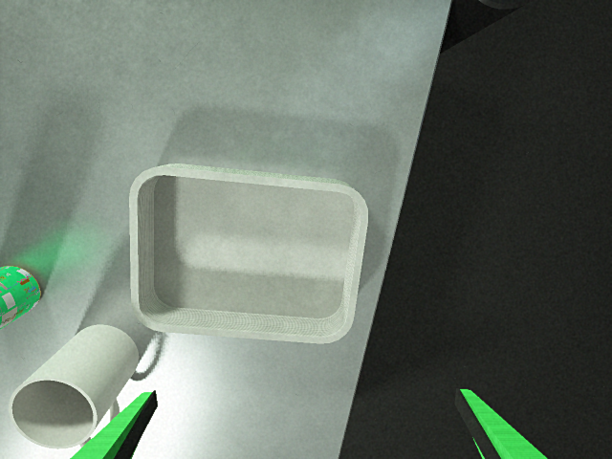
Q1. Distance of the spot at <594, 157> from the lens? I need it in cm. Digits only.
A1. 131.4

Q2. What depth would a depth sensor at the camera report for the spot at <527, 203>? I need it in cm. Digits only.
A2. 134.9

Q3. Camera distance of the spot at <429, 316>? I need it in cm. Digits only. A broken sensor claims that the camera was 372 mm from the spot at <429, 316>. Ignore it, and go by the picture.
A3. 145.3

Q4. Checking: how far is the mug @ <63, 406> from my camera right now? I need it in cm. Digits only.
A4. 36.7

